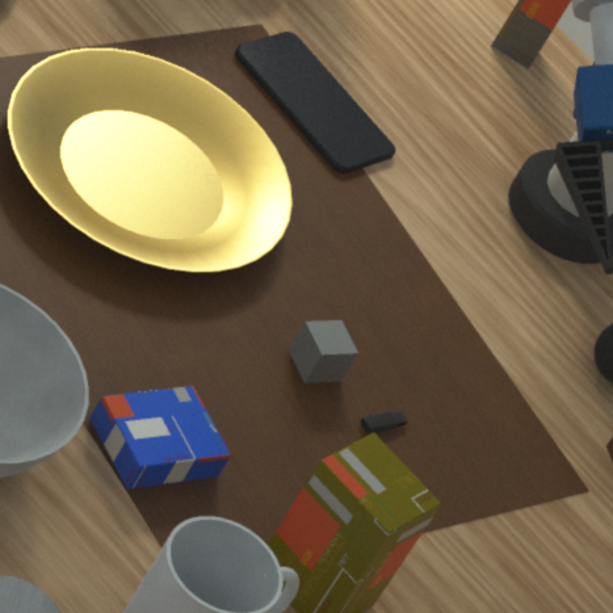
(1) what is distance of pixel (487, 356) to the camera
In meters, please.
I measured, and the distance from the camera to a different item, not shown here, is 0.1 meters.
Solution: 3.17
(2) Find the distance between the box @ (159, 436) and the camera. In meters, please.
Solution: 2.9
